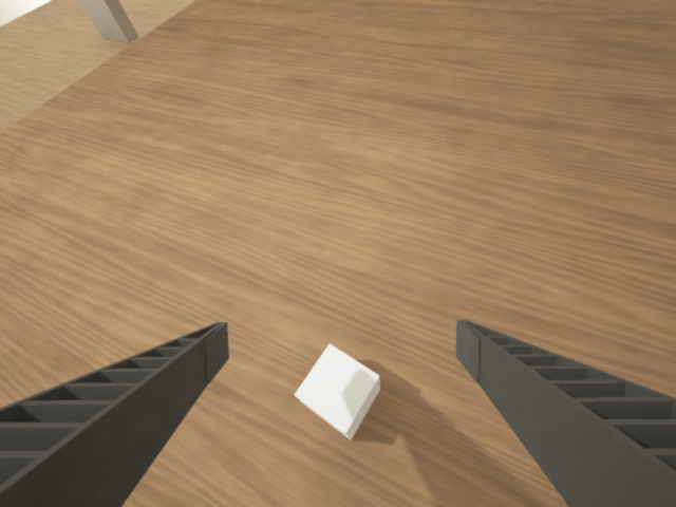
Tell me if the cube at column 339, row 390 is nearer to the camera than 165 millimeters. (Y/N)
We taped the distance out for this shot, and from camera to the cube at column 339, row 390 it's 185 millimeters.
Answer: N.
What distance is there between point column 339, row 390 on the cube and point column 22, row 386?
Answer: 240 millimeters.
